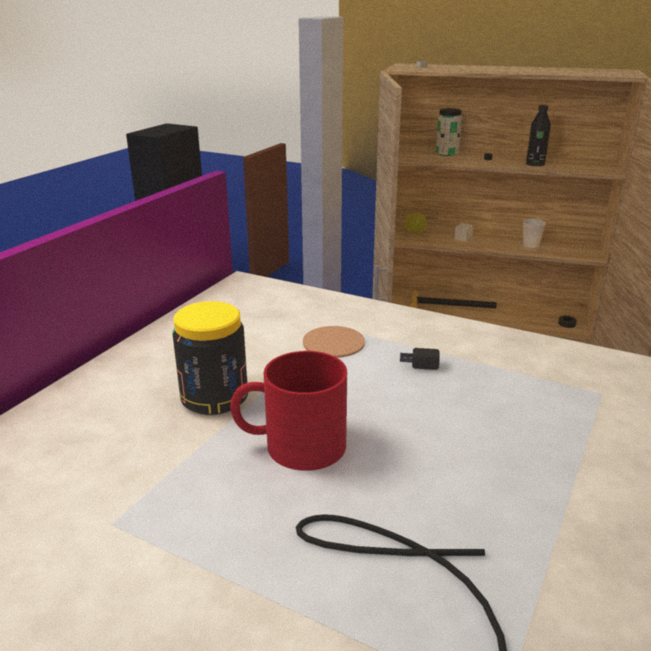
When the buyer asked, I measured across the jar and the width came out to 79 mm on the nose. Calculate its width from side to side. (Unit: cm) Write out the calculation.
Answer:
Physical size = 7.9 cm (given)
Answer: 7.9 cm
